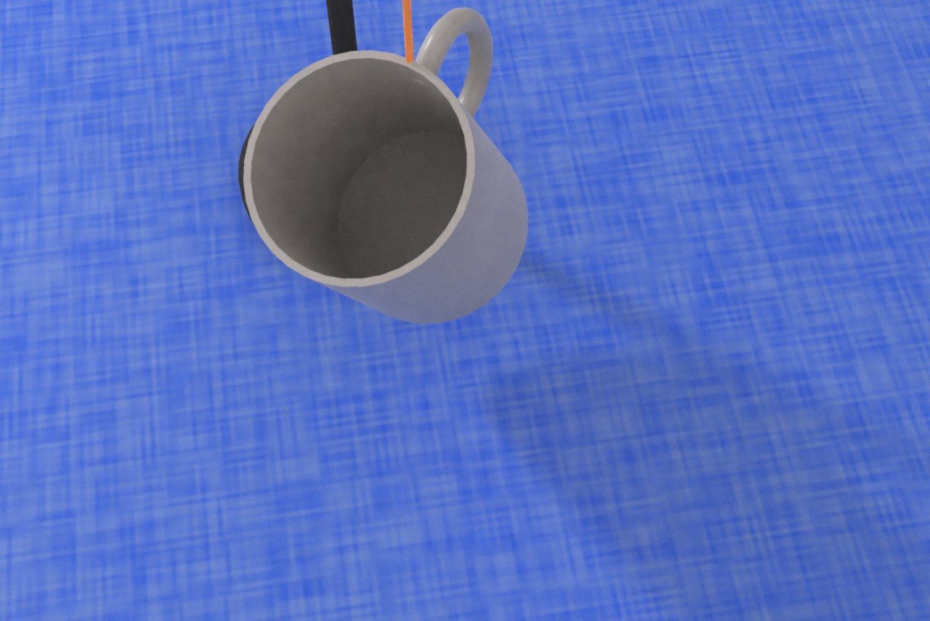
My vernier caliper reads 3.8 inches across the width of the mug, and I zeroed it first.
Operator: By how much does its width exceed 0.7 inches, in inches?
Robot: 3.1
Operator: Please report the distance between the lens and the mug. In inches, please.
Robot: 22.2
